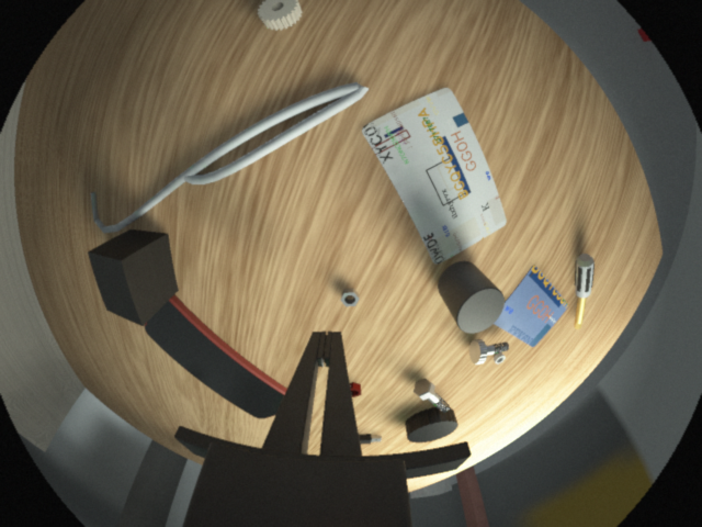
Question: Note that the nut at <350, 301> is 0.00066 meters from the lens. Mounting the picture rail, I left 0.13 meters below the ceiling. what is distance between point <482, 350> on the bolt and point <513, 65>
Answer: 0.19 meters

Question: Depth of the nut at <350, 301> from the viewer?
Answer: That 0.00066 meters doesn't fit this picture. I'd estimate 0.14 meters.

